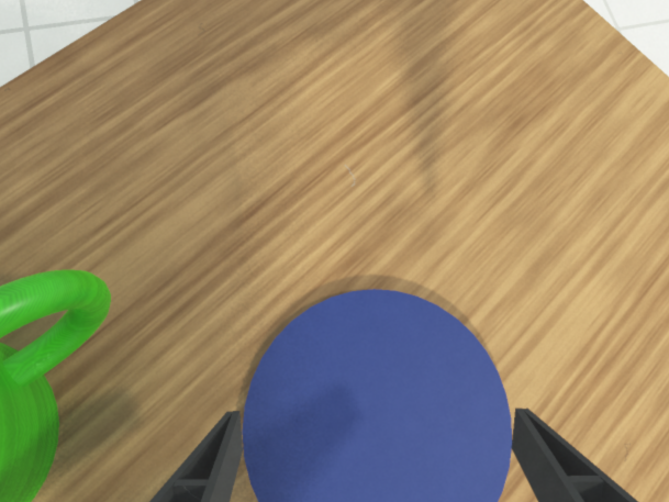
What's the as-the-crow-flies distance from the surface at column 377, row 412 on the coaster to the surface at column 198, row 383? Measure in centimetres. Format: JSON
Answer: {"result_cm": 6.2}
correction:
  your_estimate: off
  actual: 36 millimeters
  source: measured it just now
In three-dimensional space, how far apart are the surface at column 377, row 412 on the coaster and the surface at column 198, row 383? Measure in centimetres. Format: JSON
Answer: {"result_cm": 3.6}
